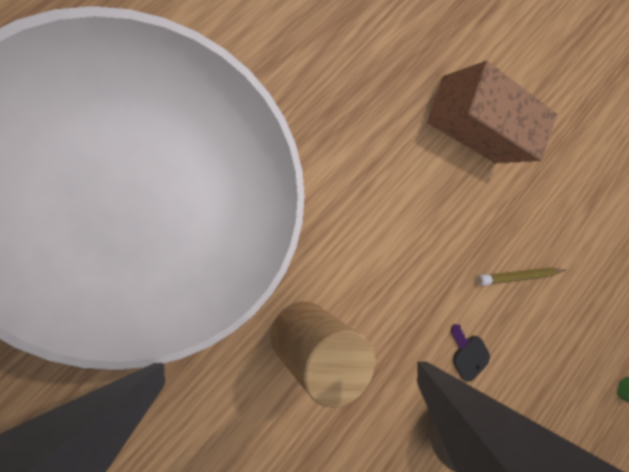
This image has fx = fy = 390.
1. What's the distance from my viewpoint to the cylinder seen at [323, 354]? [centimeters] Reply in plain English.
Along the camera's viewing axis, the cylinder seen at [323, 354] is 16.3 centimetres out.
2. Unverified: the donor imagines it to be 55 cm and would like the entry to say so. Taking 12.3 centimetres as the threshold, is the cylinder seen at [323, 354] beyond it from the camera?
Yes
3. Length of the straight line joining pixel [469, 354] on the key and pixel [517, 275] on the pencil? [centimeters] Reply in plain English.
Straight-line distance, pixel [469, 354] on the key to pixel [517, 275] on the pencil: 6.4 centimetres.
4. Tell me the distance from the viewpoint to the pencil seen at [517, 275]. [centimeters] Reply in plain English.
The camera sees the pencil seen at [517, 275] at a depth of 26.7 centimetres.
